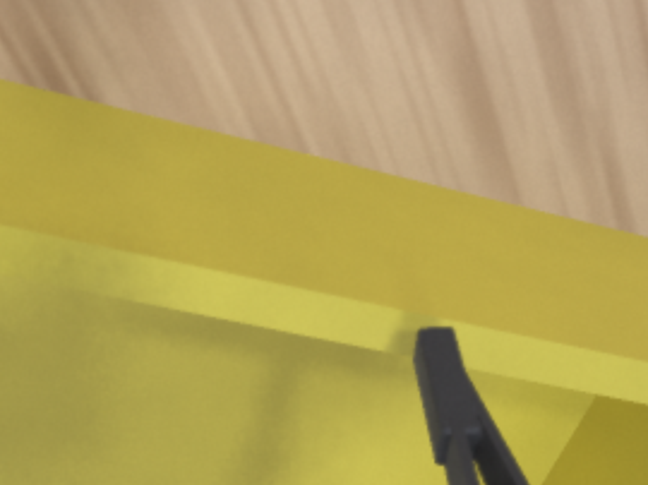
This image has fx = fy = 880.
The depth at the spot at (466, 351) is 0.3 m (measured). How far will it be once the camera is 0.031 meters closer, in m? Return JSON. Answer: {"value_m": 0.269}
